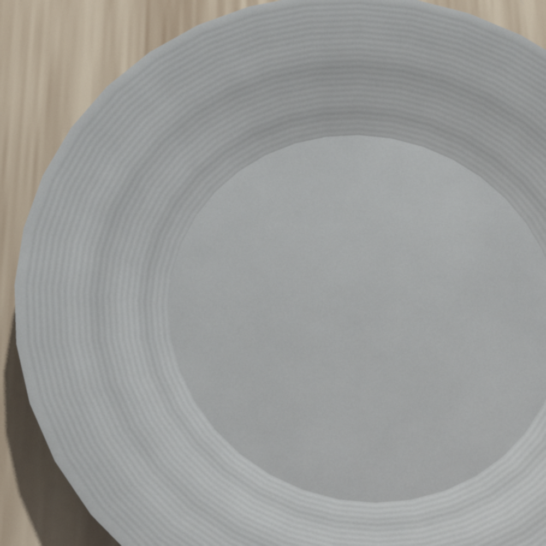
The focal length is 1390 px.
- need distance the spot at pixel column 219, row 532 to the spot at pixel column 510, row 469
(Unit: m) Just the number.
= 0.098
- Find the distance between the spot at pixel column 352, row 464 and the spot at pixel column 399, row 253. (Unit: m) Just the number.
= 0.078
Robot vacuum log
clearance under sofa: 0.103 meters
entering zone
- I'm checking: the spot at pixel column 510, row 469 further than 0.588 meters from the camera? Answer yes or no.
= no
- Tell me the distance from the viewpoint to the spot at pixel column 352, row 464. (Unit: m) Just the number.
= 0.452
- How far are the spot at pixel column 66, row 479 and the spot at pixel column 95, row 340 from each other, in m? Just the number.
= 0.045
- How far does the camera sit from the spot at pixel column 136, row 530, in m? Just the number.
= 0.423
